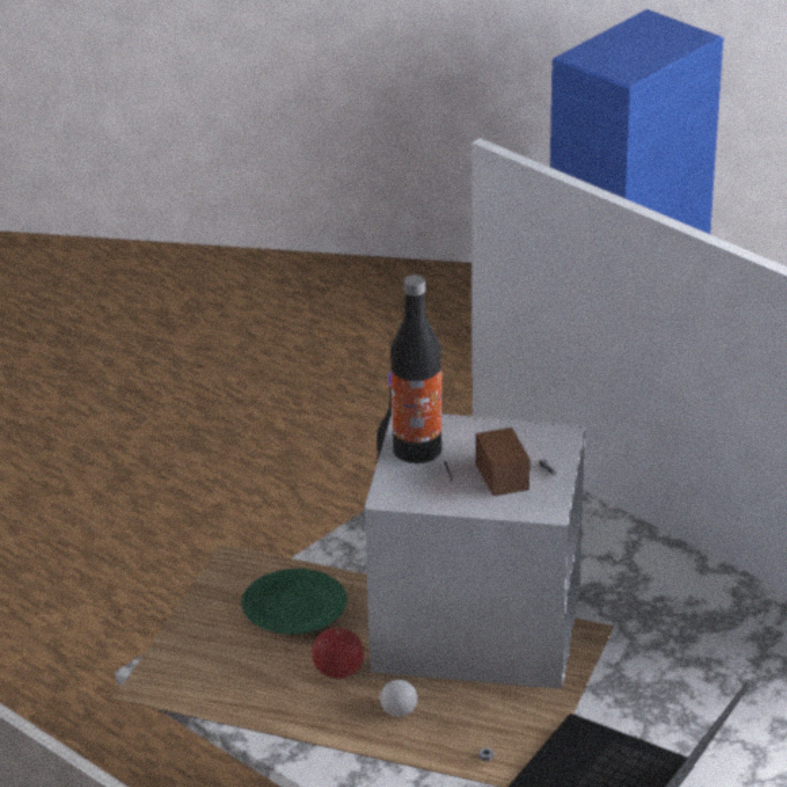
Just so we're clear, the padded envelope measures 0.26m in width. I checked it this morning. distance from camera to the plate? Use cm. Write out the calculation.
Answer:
True span ~ 16.9 cm
Edges: (241, 600), (346, 600)
Span in pixels = 346 - 241 = 105 px
Focal length ~ 2470 px
Depth = focal length * true span / span in pixels = 2470 * 16.9 / 105 = 397.6 cm
